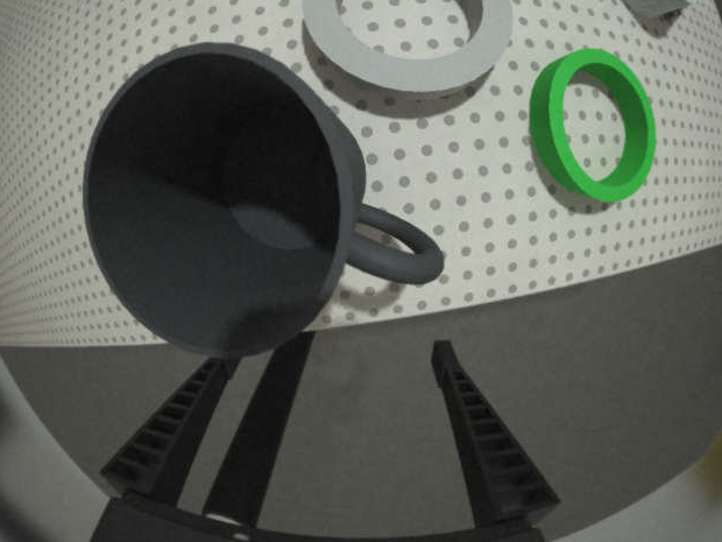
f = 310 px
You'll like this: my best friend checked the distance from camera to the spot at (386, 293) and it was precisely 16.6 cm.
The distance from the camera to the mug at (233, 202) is 14.8 cm.
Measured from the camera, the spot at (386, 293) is 16.6 cm away.
